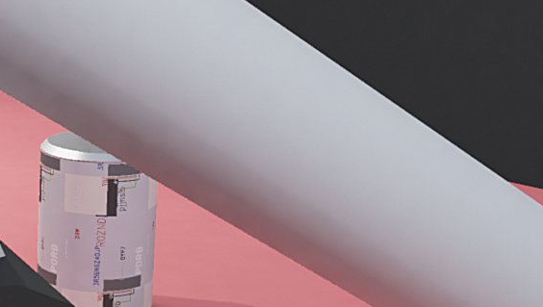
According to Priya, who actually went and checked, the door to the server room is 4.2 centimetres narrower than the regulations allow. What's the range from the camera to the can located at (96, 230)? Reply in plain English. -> It's roughly 88.9 centimetres from the lens.
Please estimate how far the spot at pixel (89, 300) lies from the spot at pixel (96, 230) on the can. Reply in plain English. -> Estimated: 4.5 centimetres.
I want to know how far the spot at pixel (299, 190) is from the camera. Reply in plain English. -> The depth is 52 centimetres.
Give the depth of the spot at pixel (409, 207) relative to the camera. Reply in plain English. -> Estimated at 54.2 centimetres.
